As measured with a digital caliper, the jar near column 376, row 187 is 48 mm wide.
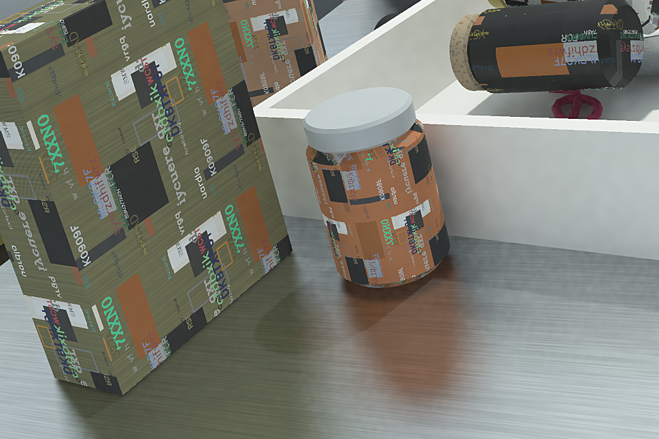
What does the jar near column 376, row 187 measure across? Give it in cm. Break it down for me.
Real span ~ 4.8 cm (given)
So the width is 4.8 cm.
